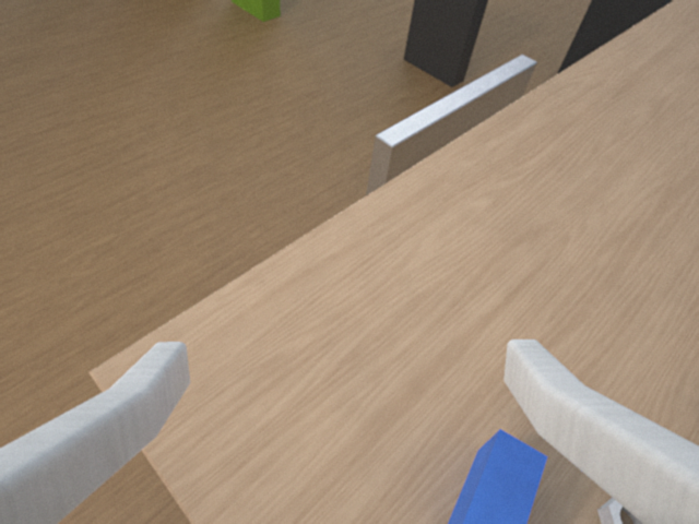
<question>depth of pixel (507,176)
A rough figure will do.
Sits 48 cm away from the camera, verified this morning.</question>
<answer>48 cm</answer>
